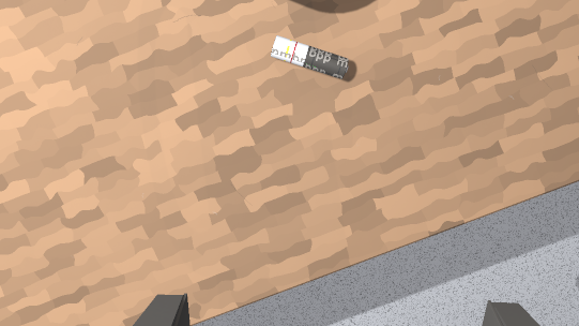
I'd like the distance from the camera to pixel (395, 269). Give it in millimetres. 1076 mm
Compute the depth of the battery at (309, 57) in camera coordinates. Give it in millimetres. 327 mm
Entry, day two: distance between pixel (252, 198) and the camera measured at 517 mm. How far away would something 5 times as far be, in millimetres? 2585 mm
